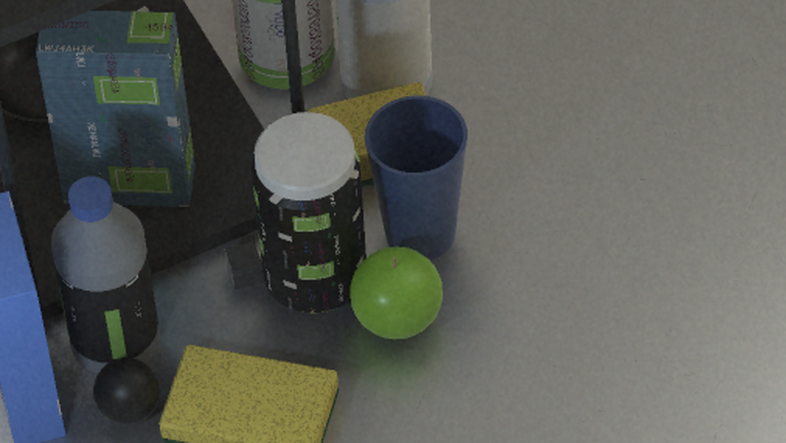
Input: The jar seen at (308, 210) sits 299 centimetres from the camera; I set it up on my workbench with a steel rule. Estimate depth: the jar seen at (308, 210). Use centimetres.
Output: 299
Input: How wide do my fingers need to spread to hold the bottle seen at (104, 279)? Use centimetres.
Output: 8
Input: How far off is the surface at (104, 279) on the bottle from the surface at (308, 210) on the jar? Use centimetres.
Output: 18
